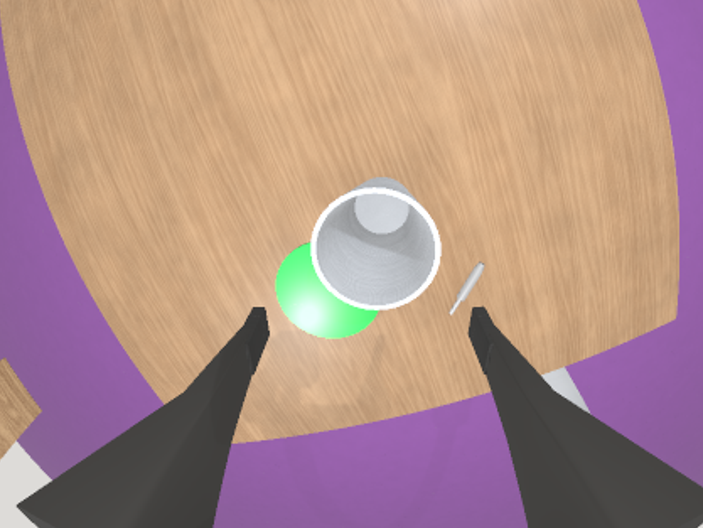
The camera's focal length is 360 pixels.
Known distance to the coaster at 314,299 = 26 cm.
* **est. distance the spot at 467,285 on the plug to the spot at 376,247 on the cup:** 7.3 cm
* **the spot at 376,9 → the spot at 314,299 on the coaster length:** 20.2 cm
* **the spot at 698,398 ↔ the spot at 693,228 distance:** 89.3 cm
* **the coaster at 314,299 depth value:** 26 cm
